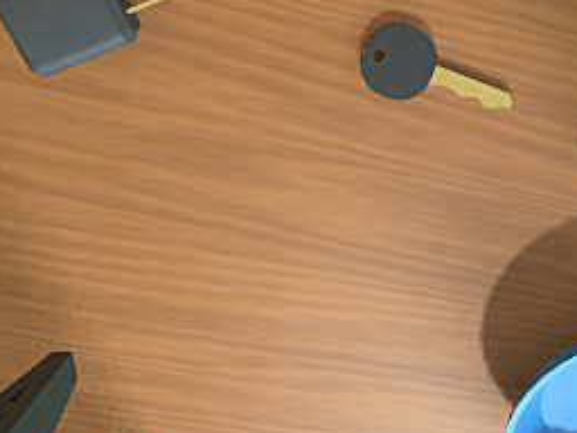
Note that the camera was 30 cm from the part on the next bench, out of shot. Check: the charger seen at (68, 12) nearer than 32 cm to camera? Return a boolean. True
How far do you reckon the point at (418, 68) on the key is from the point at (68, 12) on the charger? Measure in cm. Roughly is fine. 12
